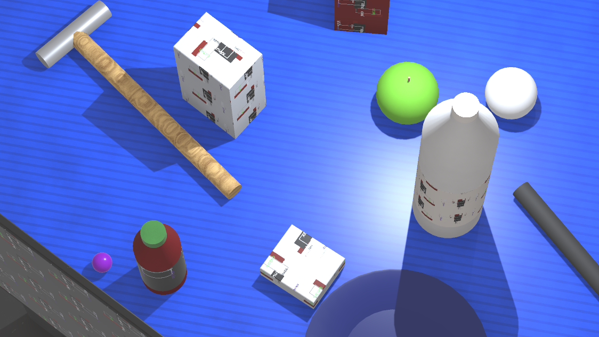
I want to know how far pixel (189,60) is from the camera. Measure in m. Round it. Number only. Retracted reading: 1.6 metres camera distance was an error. 2.1
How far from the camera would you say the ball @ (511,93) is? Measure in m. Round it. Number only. 2.1
